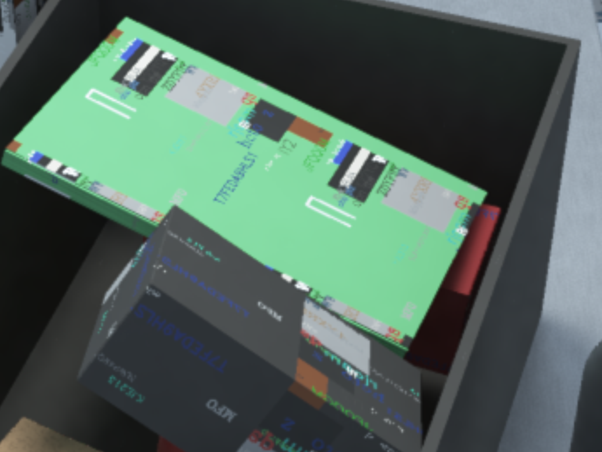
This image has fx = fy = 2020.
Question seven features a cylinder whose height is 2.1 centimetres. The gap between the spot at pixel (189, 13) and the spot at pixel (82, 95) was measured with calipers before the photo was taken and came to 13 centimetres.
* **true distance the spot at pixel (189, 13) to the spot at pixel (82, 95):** 13 centimetres
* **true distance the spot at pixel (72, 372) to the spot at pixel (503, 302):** 28.6 centimetres
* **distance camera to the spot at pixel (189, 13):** 110.5 centimetres
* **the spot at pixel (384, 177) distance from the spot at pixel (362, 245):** 6 centimetres
